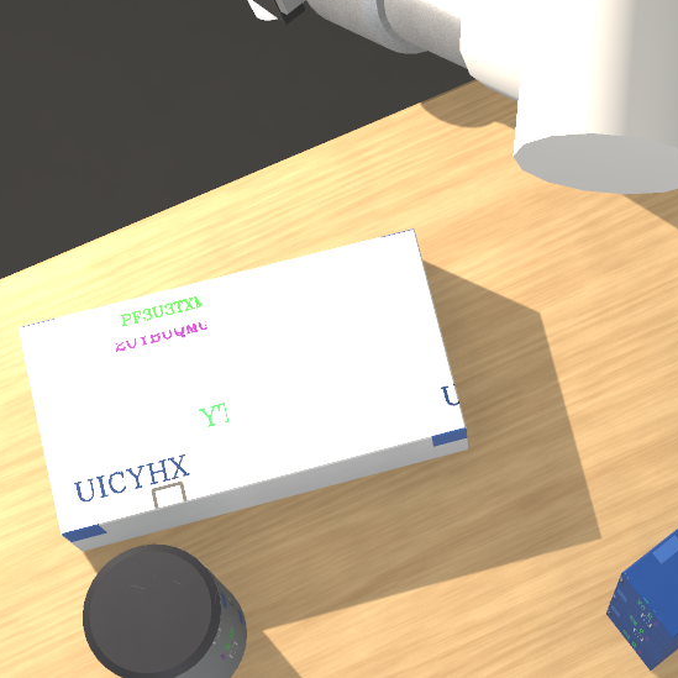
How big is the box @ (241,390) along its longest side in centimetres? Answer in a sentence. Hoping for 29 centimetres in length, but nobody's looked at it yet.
The true length of the box @ (241,390), not its pixel size, is 21.2 centimetres.
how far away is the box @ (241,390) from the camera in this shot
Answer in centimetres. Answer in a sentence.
The scene depth at the box @ (241,390) is 116.5 centimetres.
